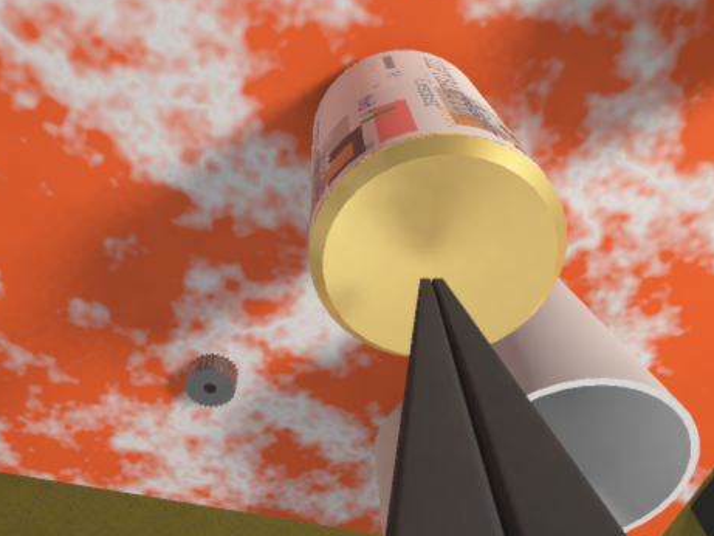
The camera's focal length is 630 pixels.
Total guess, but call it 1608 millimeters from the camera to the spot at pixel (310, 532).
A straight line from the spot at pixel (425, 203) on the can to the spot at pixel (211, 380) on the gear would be 196 millimeters long.
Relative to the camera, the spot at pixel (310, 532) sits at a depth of 1847 millimeters.
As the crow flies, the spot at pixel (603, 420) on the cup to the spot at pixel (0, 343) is 297 millimeters.
